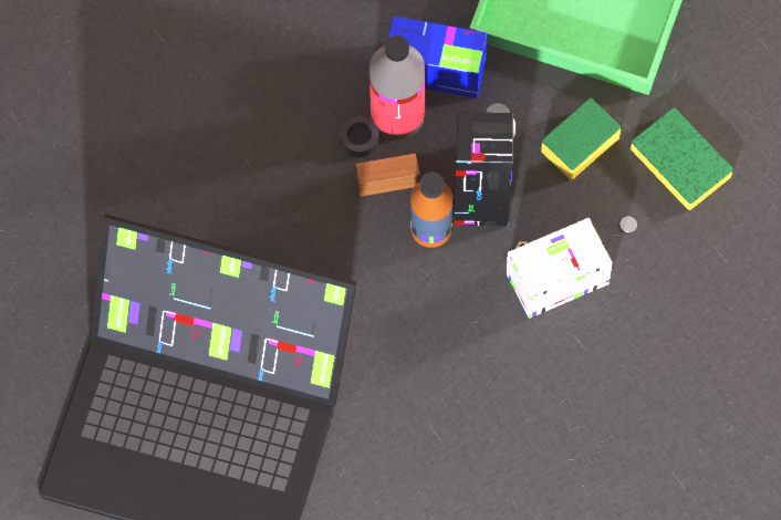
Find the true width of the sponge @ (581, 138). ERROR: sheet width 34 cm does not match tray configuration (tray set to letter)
6 cm

